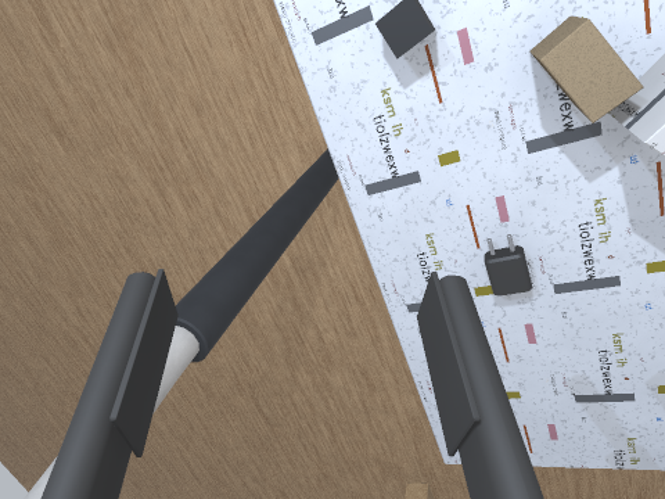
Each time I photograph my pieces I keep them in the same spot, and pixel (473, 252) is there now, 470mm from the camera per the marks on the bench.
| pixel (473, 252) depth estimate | 470mm |
